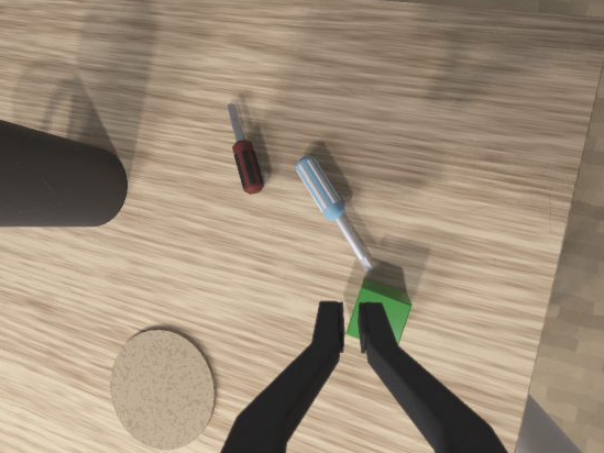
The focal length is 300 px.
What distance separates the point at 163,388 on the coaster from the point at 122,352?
Roughly 5 cm.

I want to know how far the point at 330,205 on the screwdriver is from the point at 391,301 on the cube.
I'd say 8 cm.

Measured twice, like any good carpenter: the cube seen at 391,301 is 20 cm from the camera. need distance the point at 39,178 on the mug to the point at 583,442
Straight line: 133 cm.

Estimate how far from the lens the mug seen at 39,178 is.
The camera is 22 cm from the mug seen at 39,178.

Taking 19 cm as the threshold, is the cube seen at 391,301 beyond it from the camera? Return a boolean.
true

